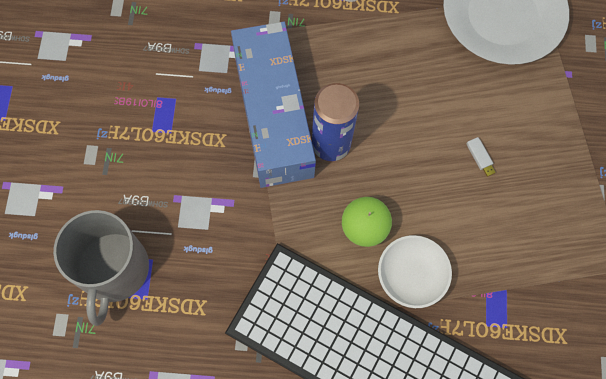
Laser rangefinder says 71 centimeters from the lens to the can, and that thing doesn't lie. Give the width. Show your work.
Distance = 71.0 cm (as stated)
Opposite edges: (313, 118), (354, 126)
Span in the image = sqrt((354 - 313)^2 + (126 - 118)^2) = 42 px
Focal length: about 740 px
Physical span = distance * span in the image / focal length = 71.0 * 42 / 740 = 4.0 cm
